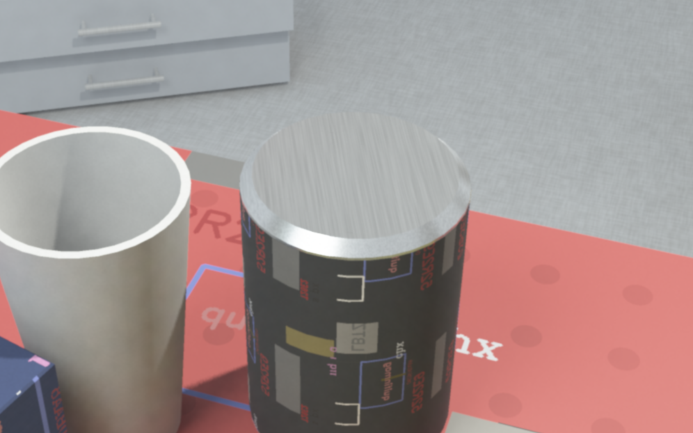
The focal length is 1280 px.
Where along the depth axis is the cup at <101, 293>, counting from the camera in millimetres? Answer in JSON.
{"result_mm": 387}
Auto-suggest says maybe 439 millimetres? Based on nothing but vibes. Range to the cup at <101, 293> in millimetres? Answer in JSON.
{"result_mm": 387}
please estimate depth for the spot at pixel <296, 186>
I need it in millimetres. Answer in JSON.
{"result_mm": 399}
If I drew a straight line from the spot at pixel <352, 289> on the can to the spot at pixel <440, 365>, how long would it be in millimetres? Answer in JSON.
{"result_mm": 59}
